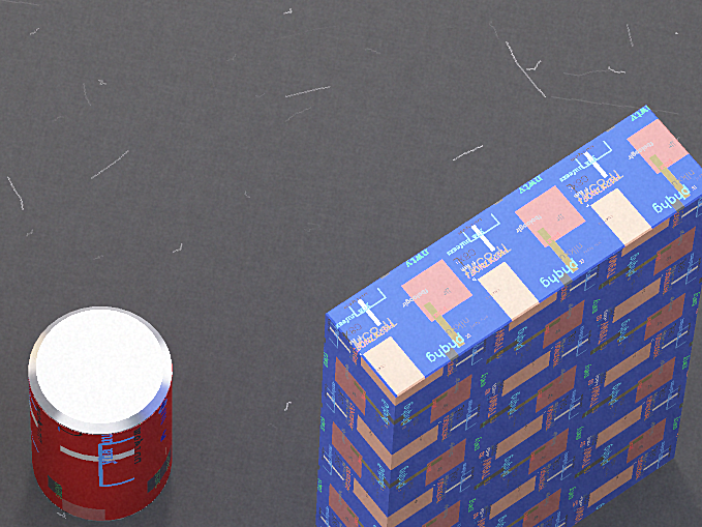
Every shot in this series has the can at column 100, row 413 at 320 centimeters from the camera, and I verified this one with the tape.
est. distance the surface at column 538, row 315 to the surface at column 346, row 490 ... 17 centimeters
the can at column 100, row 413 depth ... 320 centimeters
